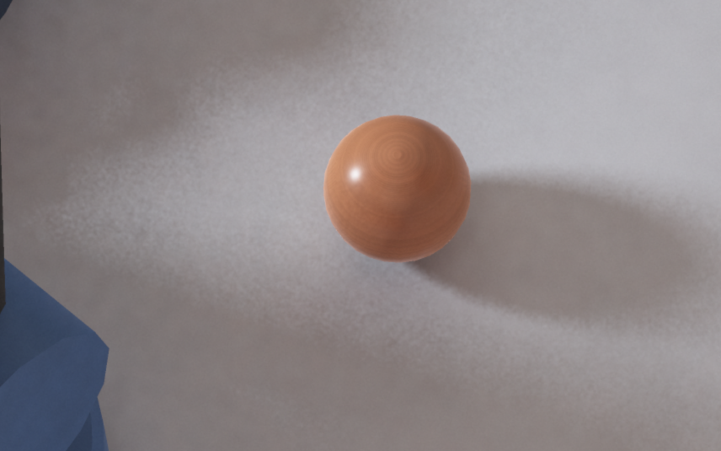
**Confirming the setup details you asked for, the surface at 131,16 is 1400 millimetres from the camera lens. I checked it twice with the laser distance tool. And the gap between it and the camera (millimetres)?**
1400 millimetres.

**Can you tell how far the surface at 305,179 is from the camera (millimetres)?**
1365 millimetres.

